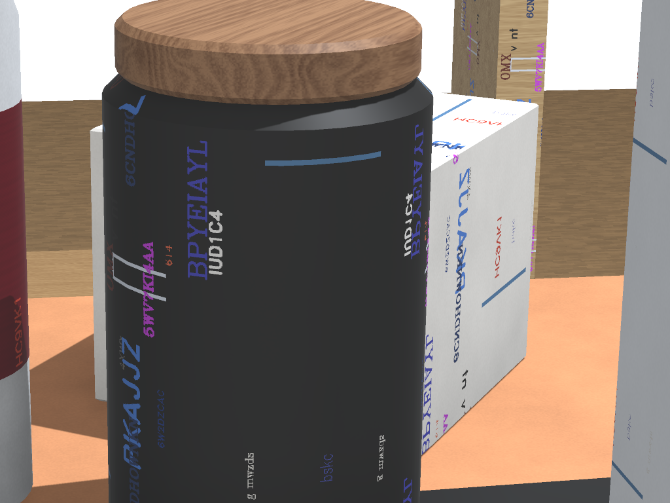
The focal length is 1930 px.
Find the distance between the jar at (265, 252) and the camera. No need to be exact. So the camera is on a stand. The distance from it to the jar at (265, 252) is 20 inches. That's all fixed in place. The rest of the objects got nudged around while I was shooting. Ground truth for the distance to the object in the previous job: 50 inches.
20 inches
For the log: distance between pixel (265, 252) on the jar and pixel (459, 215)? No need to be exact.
around 5 inches
